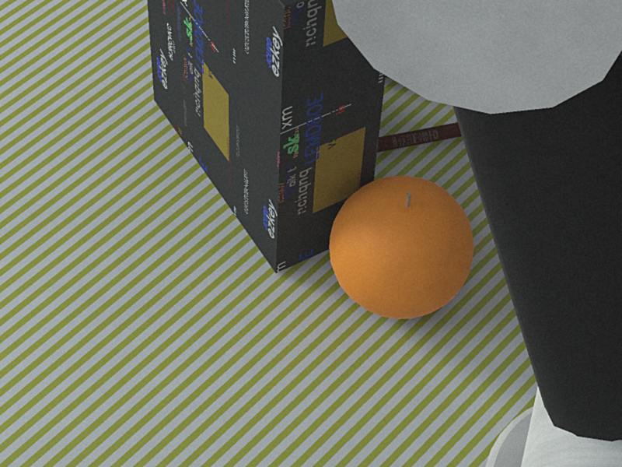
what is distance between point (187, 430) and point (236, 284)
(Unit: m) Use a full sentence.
A string stretched from point (187, 430) to point (236, 284) would measure 0.1 m.
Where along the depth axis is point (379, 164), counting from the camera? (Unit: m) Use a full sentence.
Seen from the camera, point (379, 164) lies at a depth of 0.907 m.
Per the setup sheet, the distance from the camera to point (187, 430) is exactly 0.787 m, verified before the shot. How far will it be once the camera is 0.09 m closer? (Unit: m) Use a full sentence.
That would be 0.697 m.
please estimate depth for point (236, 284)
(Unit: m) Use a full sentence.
Seen from the camera, point (236, 284) lies at a depth of 0.847 m.
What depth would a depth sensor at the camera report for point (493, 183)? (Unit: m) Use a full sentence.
Point (493, 183) is at a depth of 0.532 m.
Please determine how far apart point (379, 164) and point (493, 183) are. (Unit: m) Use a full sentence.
The distance from point (379, 164) to point (493, 183) is 0.377 m.
